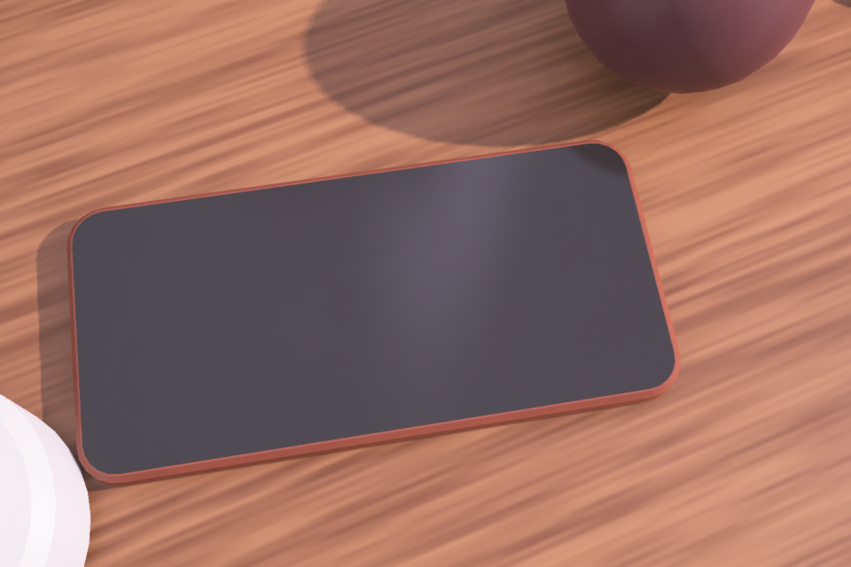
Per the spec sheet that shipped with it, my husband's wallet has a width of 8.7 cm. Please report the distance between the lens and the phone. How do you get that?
Actual size ≈ 7.7 cm
Edge pixels: (341, 174), (385, 443)
Size in the image = √((385 - 341)² + (443 - 174)²) = 273 px
Focal length ≈ 1000 px
Distance = focal length · actual size / size in the image = 1000 · 7.7 / 273 = 28.2 cm
